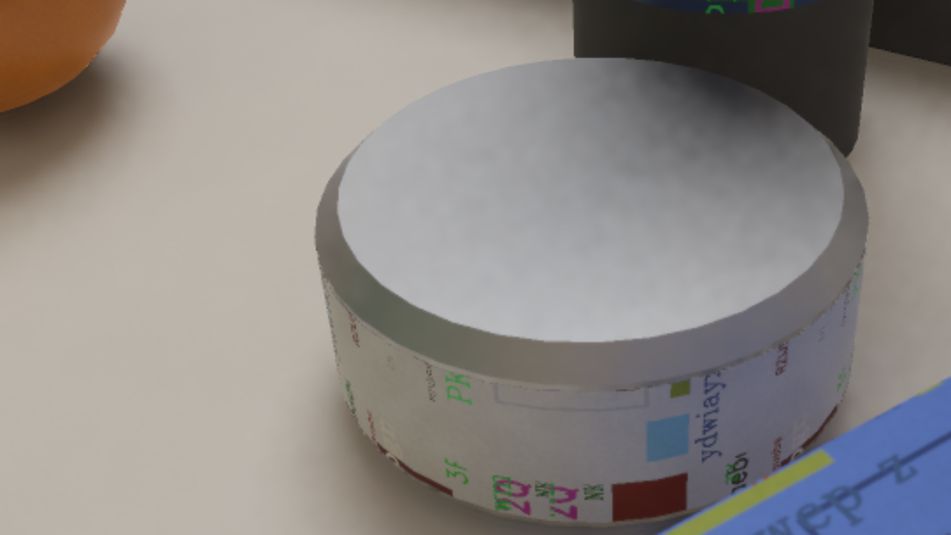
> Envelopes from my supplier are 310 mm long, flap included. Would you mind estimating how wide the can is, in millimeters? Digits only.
78
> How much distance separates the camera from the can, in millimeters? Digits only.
180
